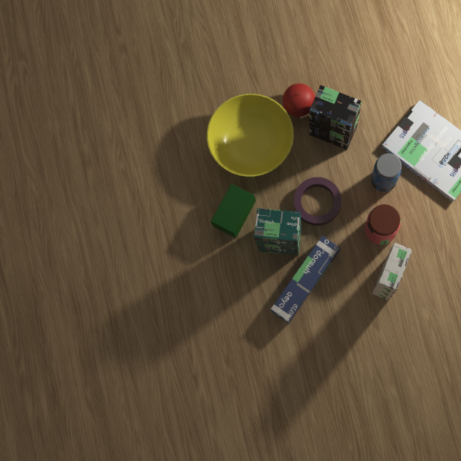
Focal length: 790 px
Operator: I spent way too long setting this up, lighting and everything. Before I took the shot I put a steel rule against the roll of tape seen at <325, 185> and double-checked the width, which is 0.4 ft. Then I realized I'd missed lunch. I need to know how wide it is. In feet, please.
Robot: 0.4
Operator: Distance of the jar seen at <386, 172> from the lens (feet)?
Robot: 6.5
